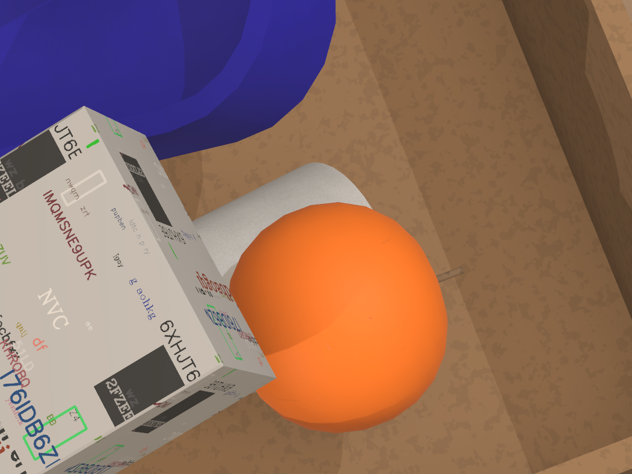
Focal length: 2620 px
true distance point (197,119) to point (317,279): 6.4 centimetres
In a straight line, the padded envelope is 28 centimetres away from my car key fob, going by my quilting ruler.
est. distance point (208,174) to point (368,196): 6.2 centimetres
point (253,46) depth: 83.4 centimetres
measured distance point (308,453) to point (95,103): 16.7 centimetres
